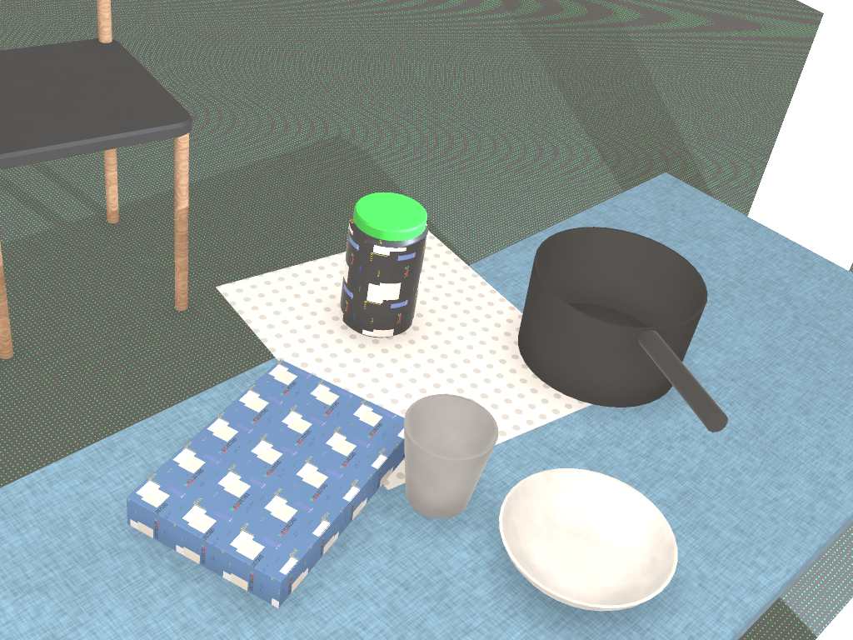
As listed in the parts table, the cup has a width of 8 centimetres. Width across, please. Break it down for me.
Physical span = 8.0 cm (as stated)
No estimate is needed, so the answer is 8.0 cm.
